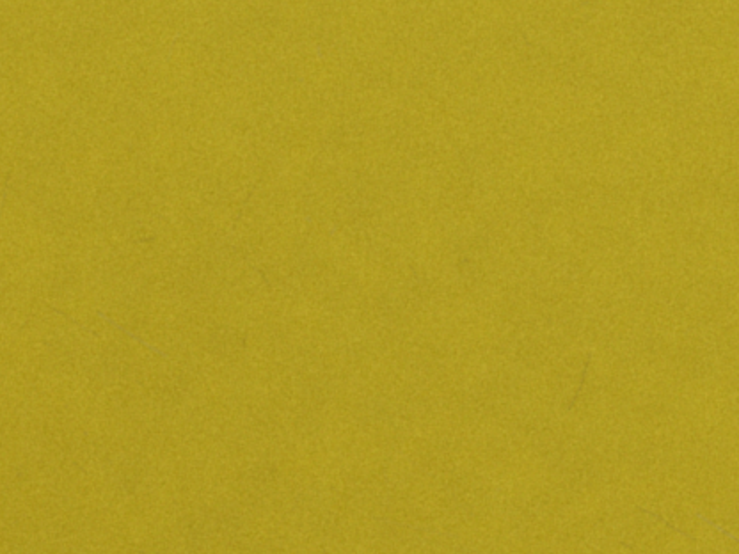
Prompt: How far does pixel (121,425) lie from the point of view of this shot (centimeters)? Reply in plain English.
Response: Pixel (121,425) sits about 26.7 cm away.

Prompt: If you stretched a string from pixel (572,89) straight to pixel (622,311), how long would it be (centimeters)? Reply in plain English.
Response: That's roughly 1.6 cm.

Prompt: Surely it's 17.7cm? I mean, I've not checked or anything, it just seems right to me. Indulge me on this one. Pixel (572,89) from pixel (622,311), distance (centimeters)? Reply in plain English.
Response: roughly 1.6 cm

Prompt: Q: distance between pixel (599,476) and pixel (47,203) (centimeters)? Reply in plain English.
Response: I'd say 5.5 cm.

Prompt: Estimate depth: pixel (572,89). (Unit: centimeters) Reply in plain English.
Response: That's 22.6 cm.

